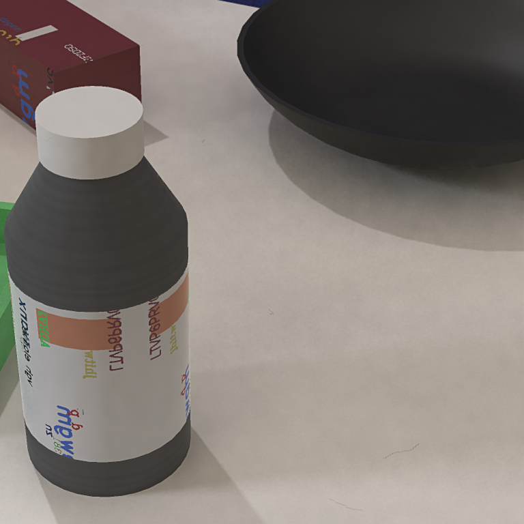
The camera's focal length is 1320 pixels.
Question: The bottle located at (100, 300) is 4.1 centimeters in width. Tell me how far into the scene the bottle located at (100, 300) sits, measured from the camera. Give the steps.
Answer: Real size = 4.1 cm (given)
Edge pixels: (10, 295), (188, 287)
Size in the image = √((188 - 10)² + (295 - 287)²) = 178 px
Distance = focal length · real size / size in the image = 1320 · 4.1 / 178 = 30.4 cm
